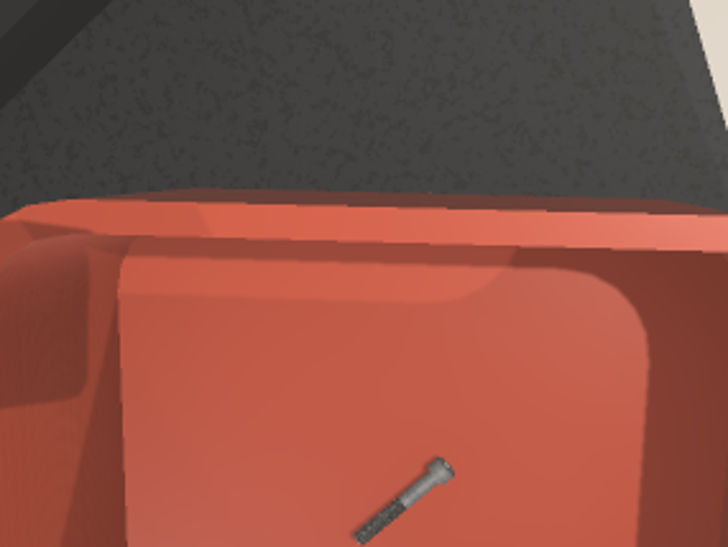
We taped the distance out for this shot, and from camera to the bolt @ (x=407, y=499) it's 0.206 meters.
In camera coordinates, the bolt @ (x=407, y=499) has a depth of 0.206 meters.
